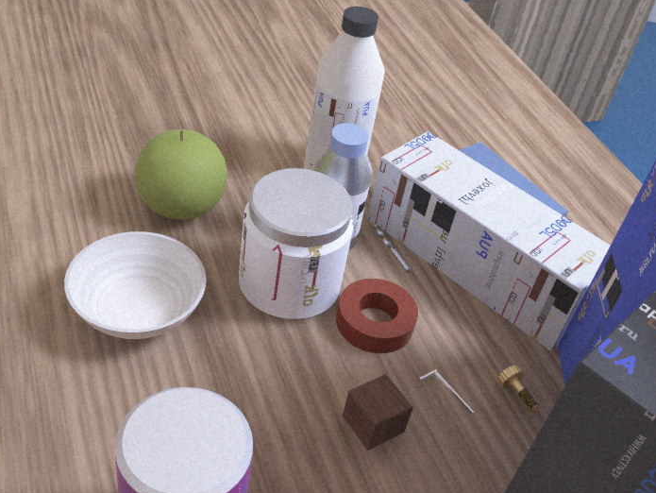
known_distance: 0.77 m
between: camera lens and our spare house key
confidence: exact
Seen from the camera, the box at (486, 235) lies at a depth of 0.65 m.
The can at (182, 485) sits 0.404 m from the camera.
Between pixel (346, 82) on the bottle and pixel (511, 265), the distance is 0.21 m.
